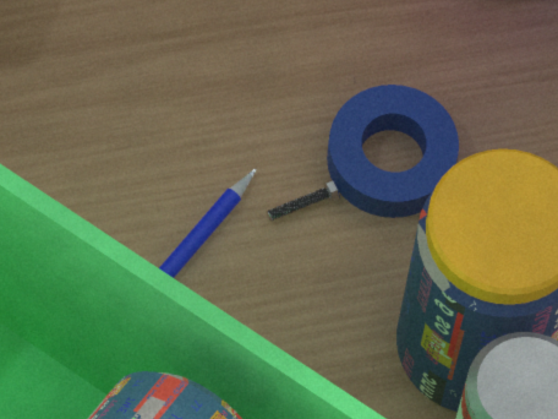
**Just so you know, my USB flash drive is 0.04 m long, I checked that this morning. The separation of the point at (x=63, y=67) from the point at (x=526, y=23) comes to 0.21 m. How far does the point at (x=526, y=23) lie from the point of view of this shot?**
Around 1.38 m

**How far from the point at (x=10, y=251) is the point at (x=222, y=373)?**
Around 0.11 m

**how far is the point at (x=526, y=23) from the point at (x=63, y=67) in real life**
0.21 m

